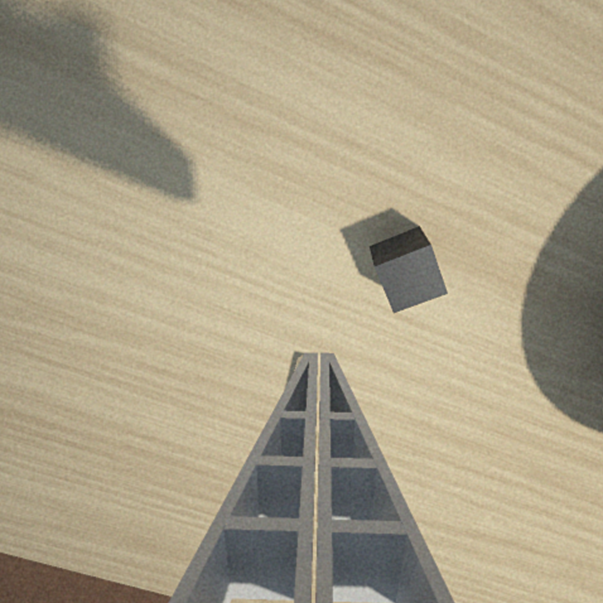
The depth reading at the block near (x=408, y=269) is 6.9 inches.
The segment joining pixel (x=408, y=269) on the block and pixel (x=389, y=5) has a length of 3.9 inches.
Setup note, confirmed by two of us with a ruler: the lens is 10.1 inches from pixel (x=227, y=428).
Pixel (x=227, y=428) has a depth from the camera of 10.1 inches.
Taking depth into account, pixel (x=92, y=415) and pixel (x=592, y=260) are 11.1 inches apart.
